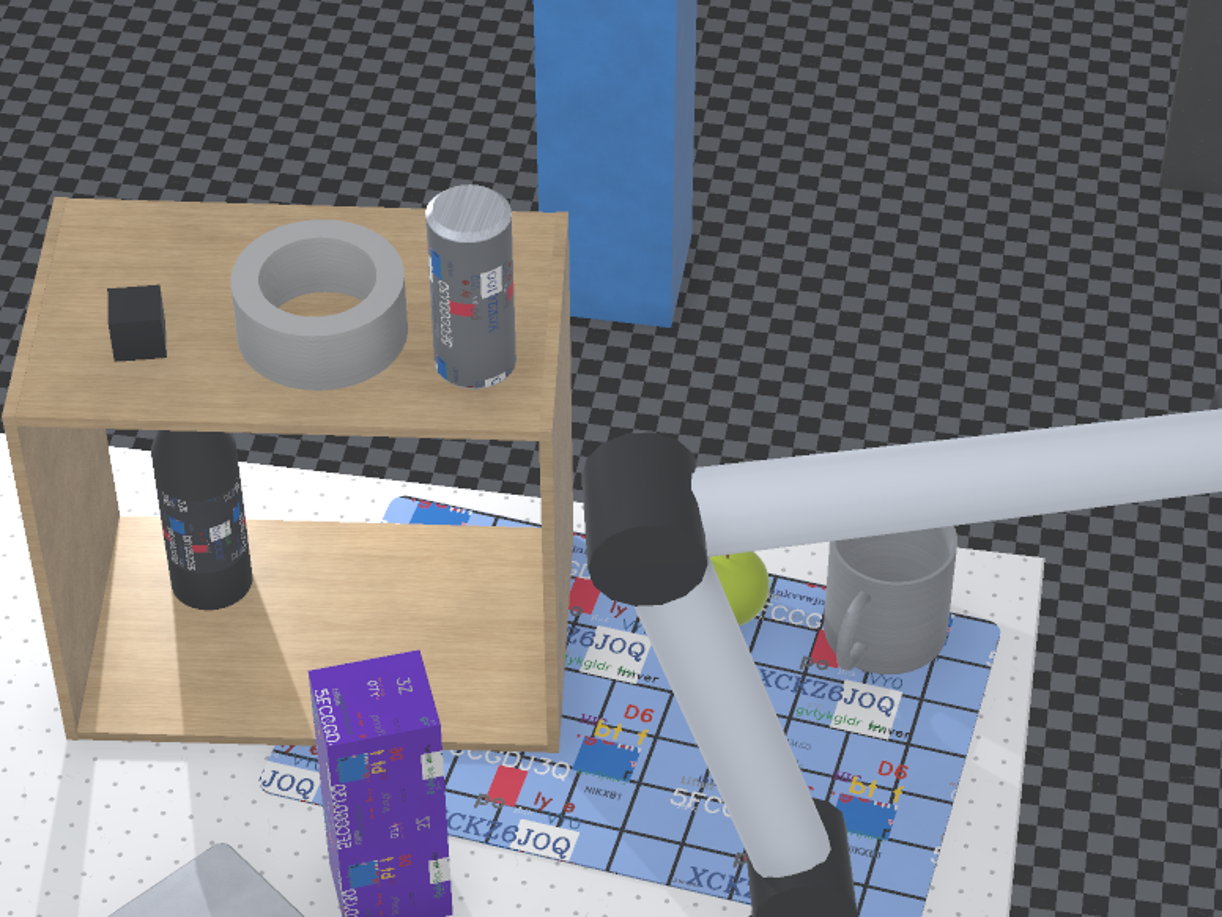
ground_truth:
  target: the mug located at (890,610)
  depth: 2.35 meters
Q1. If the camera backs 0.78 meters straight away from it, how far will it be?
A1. 3.13 meters

